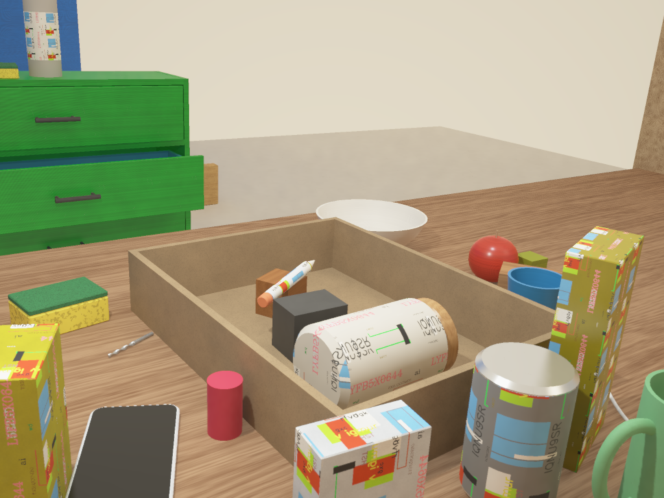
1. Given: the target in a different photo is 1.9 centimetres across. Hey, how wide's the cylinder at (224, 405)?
2.9 centimetres
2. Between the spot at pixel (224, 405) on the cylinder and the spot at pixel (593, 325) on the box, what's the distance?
29.8 centimetres
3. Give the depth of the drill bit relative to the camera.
70.7 centimetres
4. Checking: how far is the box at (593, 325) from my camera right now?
50.8 centimetres
